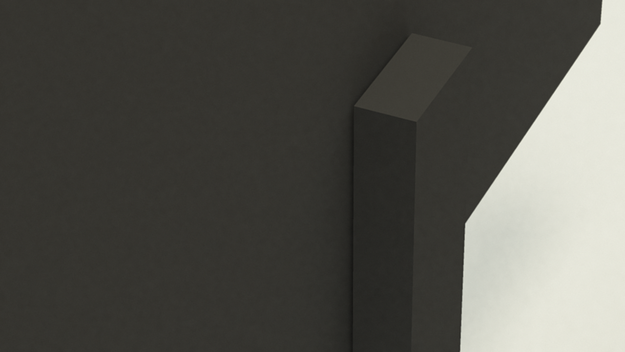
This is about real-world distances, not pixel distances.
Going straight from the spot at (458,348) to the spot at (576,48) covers 8.7 in.
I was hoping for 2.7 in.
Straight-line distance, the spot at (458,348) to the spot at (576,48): 8.7 in.
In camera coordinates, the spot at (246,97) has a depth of 30 in.
